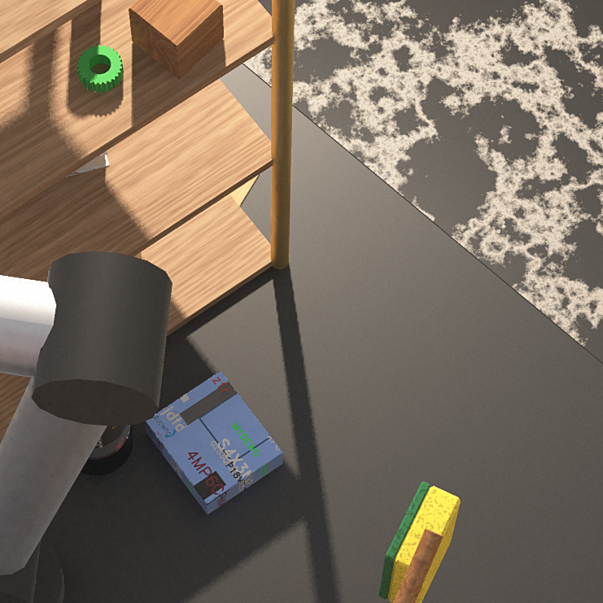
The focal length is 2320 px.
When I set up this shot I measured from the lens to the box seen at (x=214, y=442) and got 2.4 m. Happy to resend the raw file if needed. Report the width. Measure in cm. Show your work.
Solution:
Depth = 240.0 cm (from the question)
Endpoints: (175, 471), (252, 413)
Size in pixels = sqrt((252 - 175)**2 + (471 - 413)**2) = 96 px
True size = depth * size in pixels / focal length = 240.0 * 96 / 2320 = 9.9 cm
